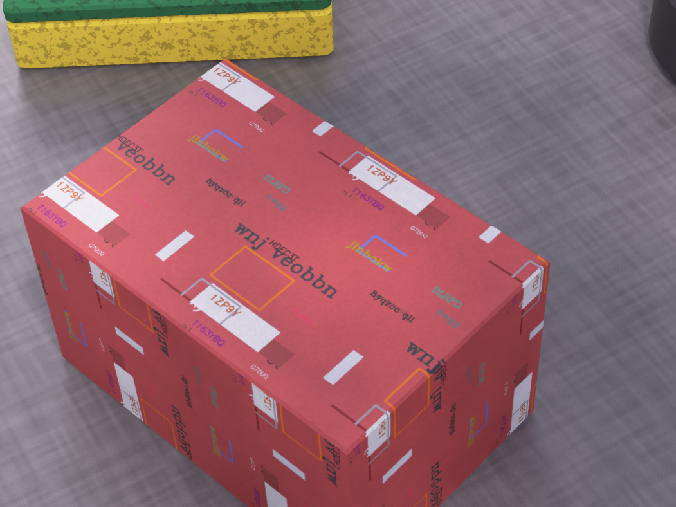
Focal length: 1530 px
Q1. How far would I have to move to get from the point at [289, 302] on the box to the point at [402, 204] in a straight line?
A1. approx. 43 mm

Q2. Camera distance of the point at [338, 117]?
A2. approx. 513 mm

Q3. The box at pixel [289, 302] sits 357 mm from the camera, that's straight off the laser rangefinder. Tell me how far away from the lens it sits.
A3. 357 mm

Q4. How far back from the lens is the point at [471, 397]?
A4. approx. 370 mm

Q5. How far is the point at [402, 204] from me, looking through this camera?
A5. approx. 376 mm

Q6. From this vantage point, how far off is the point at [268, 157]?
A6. approx. 388 mm

